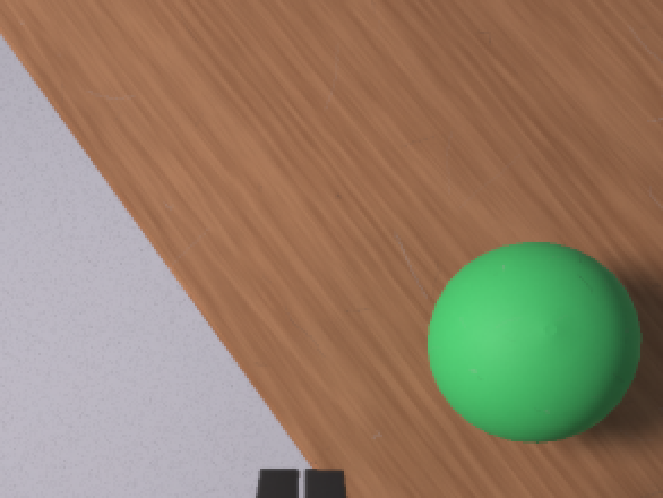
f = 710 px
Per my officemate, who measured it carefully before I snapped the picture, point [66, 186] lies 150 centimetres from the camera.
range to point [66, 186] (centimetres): 150
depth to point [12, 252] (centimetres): 147.6
